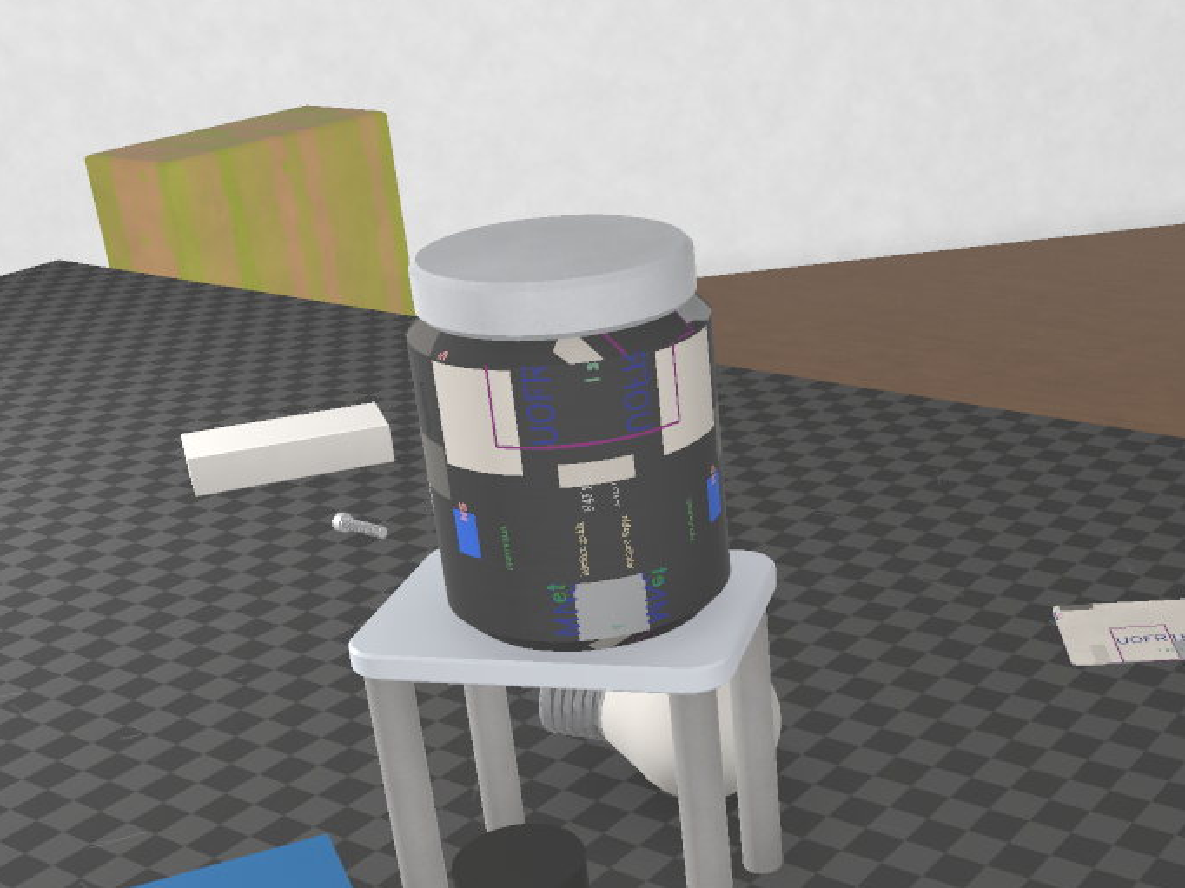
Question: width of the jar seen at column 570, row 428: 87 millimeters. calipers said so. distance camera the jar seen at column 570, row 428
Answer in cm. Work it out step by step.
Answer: Physical size = 8.7 cm (as stated)
Opposite edges: (423, 444), (718, 422)
Size in pixels = √((718 - 423)² + (444 - 422)²) = 296 px
Focal length ≈ 1740 px
Depth = focal length · physical size / size in pixels = 1740 · 8.7 / 296 = 51.1 cm
